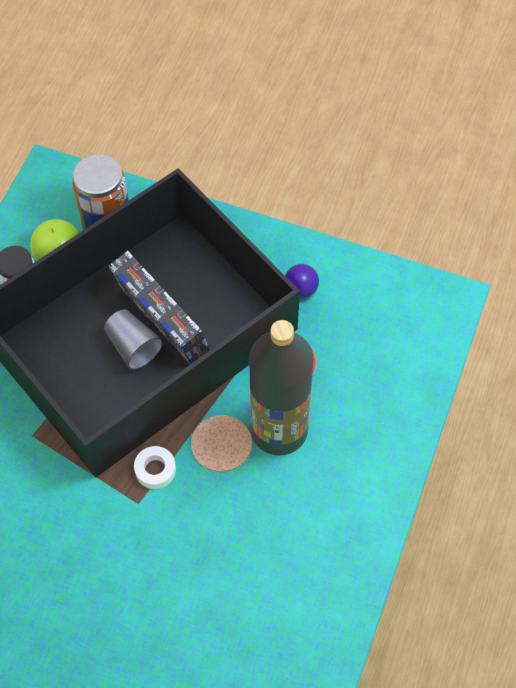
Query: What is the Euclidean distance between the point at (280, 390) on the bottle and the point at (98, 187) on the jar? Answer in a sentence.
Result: From the point at (280, 390) on the bottle to the point at (98, 187) on the jar it is 48 cm.
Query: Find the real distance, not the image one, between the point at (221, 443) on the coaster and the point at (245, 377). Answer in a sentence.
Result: Measured in 3D, the distance from the point at (221, 443) on the coaster to the point at (245, 377) is 12 cm.
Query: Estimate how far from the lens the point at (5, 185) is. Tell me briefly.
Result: The camera depth at the point at (5, 185) is 312 cm.
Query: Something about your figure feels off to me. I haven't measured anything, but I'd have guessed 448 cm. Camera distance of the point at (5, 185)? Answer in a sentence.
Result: Along the camera's viewing axis, the point at (5, 185) is 312 cm out.
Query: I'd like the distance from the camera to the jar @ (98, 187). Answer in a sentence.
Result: The jar @ (98, 187) has a depth from the camera of 187 cm.
